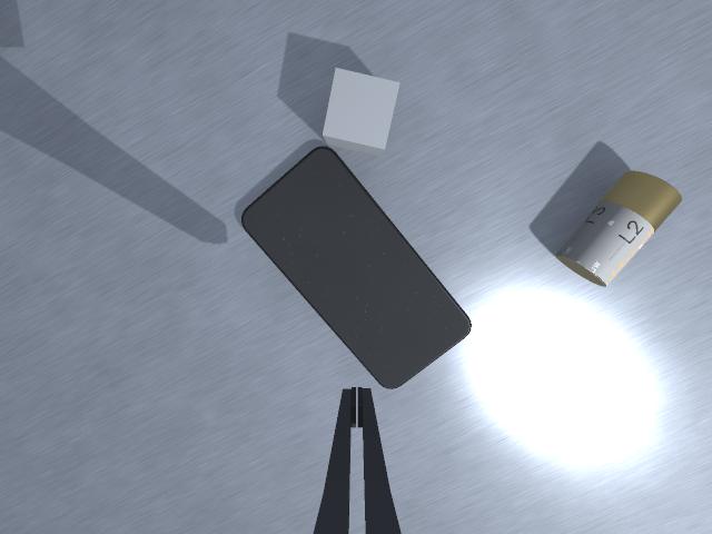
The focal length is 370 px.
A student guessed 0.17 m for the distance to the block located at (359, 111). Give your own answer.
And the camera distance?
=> 0.196 m.
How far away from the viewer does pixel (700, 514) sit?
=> 0.274 m.
